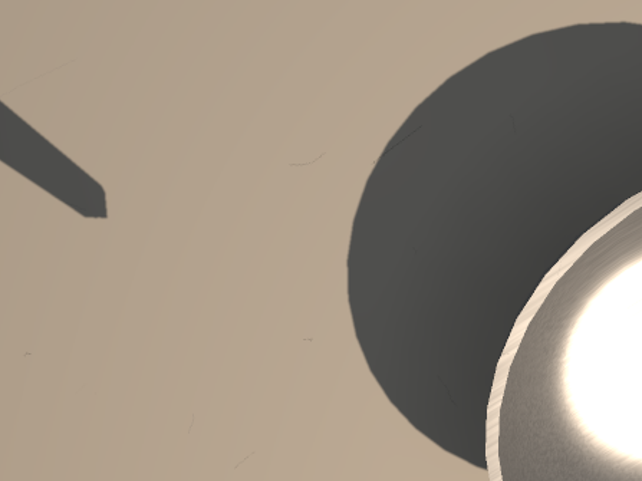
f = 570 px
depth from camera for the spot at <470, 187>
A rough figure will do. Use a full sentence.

The distance between the lens and the spot at <470, 187> is 0.16 meters.

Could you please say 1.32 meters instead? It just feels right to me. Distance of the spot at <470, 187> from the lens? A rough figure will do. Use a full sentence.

The z-distance from the camera to the spot at <470, 187> is 0.16 meters.

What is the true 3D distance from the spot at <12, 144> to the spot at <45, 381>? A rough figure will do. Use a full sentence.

Between the spot at <12, 144> and the spot at <45, 381>, the distance is 0.07 meters.

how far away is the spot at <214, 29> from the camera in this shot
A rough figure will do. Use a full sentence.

Relative to the camera, the spot at <214, 29> sits at a depth of 0.16 meters.

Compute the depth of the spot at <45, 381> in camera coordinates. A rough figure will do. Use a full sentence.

The spot at <45, 381> sits 0.18 meters from the camera.

